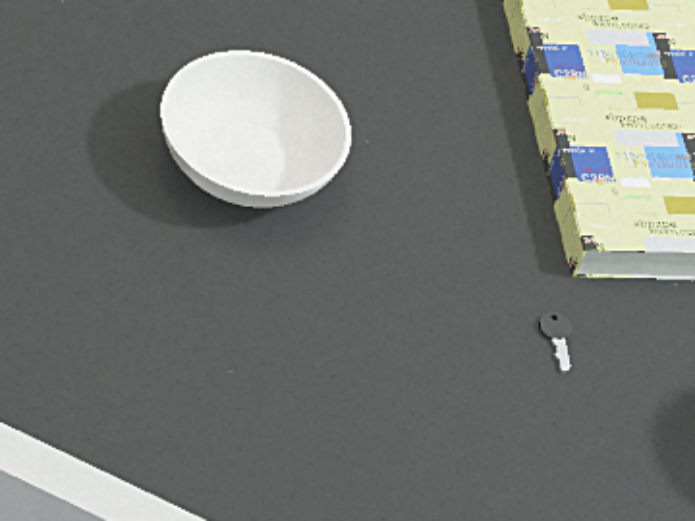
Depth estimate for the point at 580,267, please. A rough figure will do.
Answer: 1.6 metres
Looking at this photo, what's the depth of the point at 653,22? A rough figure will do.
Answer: 1.7 metres
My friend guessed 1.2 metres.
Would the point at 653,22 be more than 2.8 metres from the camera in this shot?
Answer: no
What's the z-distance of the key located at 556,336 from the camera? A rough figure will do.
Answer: 1.6 metres
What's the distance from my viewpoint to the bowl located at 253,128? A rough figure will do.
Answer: 1.6 metres
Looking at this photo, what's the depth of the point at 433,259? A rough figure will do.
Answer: 1.6 metres
